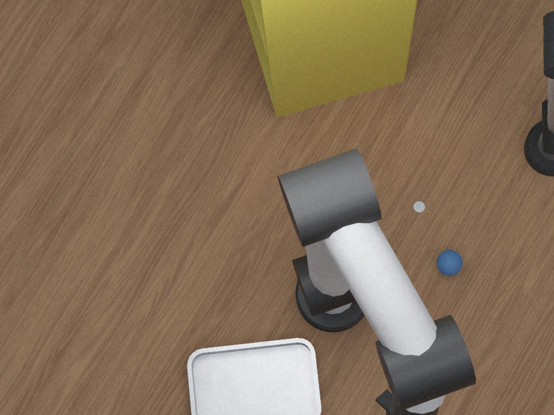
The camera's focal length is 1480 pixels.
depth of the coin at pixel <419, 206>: 2.5 m
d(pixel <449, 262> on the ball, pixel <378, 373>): 0.2 m
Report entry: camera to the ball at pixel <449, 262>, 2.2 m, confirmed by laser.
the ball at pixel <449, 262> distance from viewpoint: 2.2 m
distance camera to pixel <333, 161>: 1.6 m
